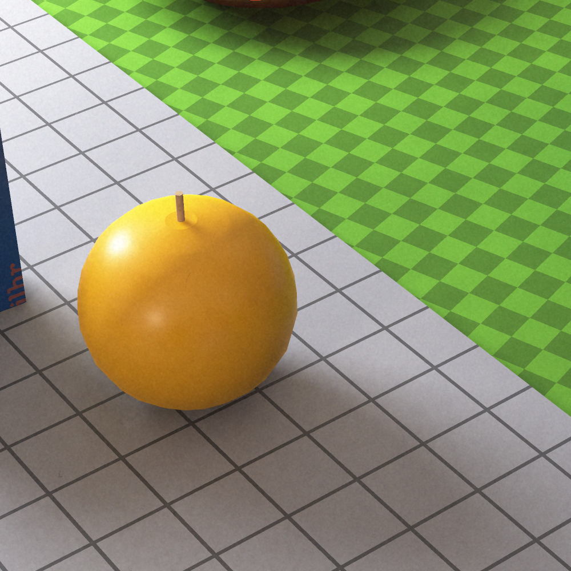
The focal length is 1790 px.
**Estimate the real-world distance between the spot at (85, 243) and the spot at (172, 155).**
Estimated: 2.6 inches.

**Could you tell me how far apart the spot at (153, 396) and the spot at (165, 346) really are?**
approx 0.9 inches

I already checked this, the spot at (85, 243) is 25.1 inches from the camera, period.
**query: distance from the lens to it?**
It's 25.1 inches away.

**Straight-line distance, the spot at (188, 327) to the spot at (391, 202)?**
6 inches

